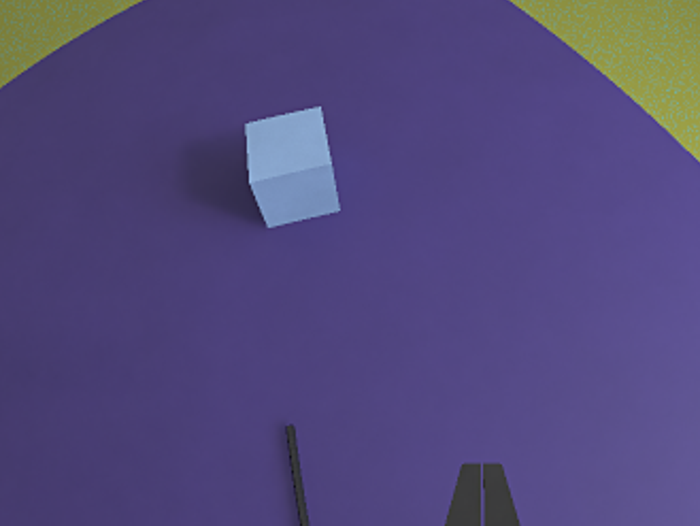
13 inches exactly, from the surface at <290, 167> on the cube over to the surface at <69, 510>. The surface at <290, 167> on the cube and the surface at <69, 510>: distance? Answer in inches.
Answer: 13
